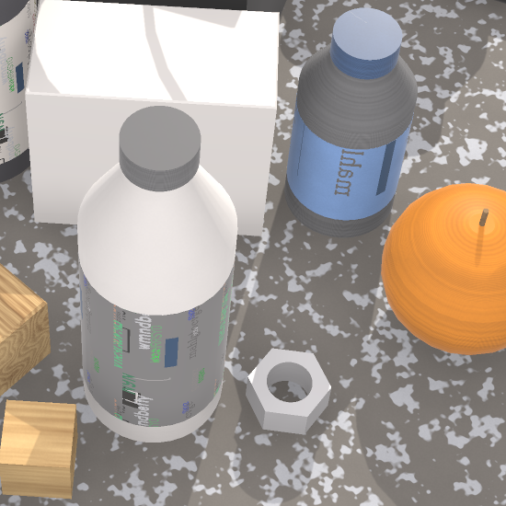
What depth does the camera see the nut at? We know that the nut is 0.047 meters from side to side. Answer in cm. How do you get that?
True size = 4.7 cm (given)
Opposite edges: (246, 386), (328, 396)
Size in the image = sqrt((328 - 246)**2 + (396 - 386)**2) = 83 px
Focal length ~ 1660 px
Distance = focal length * true size / size in the image = 1660 * 4.7 / 83 = 94.0 cm
